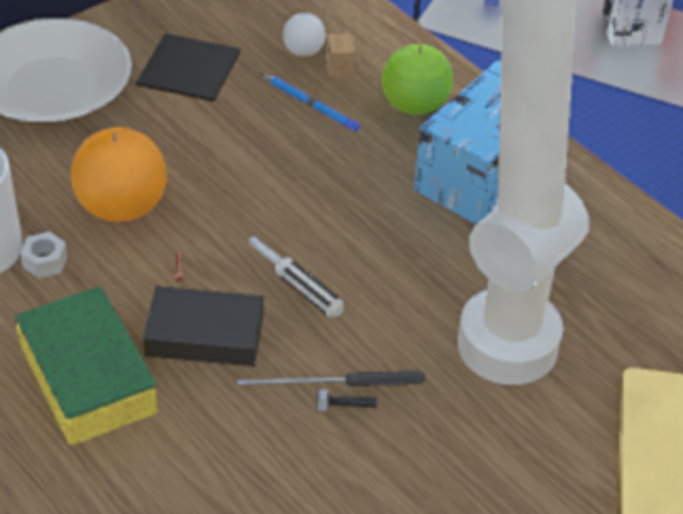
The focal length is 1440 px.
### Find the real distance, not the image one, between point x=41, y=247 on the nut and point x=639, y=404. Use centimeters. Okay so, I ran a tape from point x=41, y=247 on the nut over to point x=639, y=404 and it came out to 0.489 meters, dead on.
48.9 centimeters

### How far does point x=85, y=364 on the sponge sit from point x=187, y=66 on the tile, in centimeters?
around 38.9 centimeters

